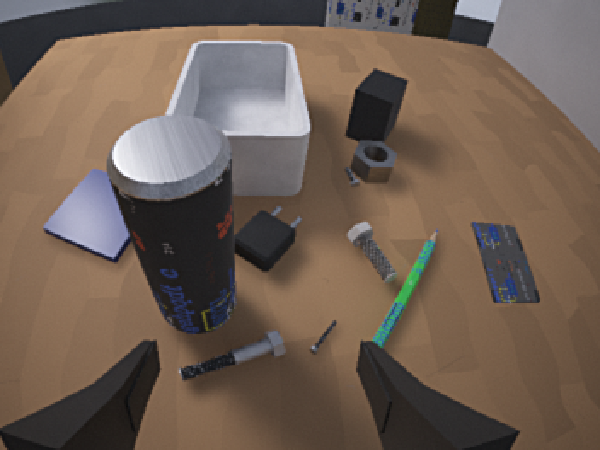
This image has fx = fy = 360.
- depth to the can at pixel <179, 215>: 13cm
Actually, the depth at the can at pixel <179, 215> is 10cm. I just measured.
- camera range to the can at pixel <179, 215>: 10cm
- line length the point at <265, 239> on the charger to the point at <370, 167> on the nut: 9cm
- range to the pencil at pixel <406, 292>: 19cm
